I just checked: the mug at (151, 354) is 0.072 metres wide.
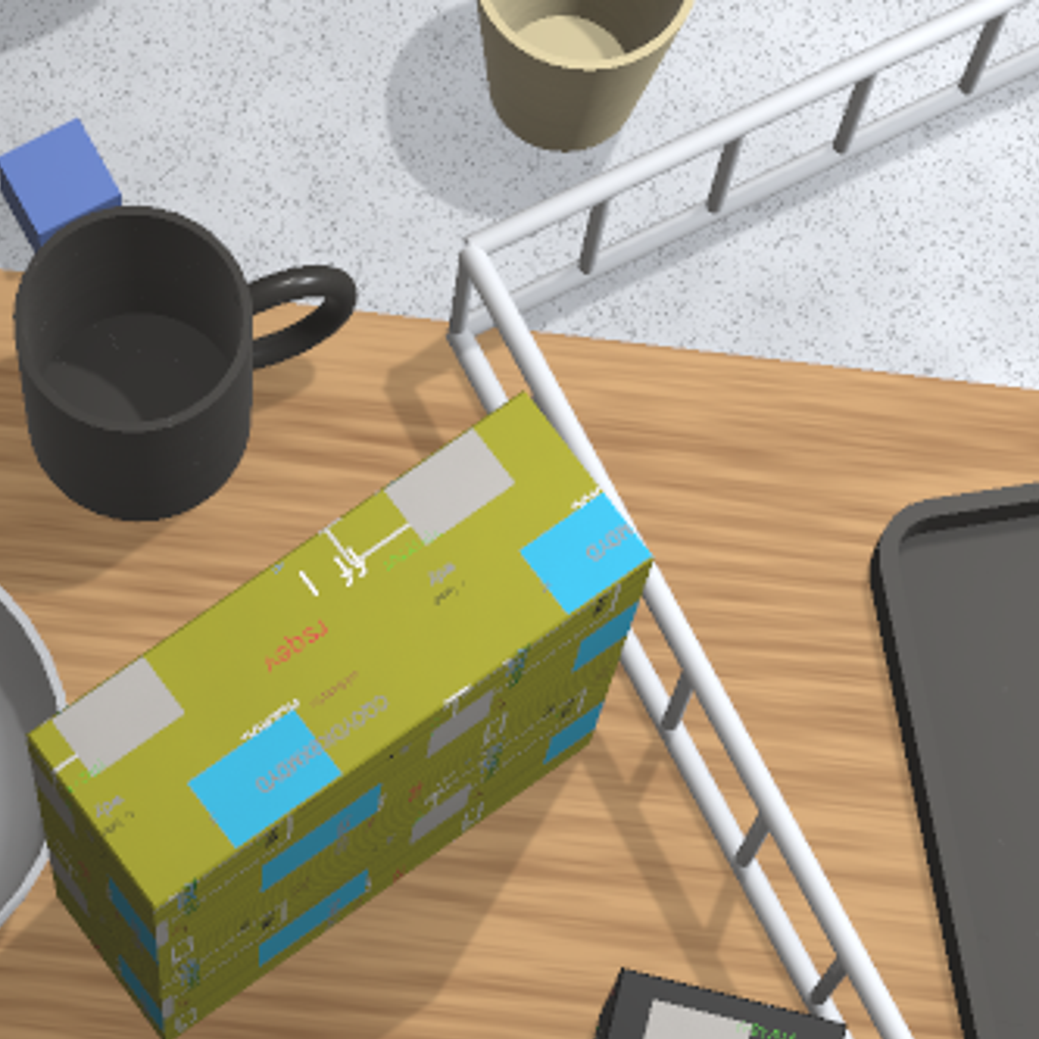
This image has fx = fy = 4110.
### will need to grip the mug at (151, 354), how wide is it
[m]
0.072 metres

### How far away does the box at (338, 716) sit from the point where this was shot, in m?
0.95 metres

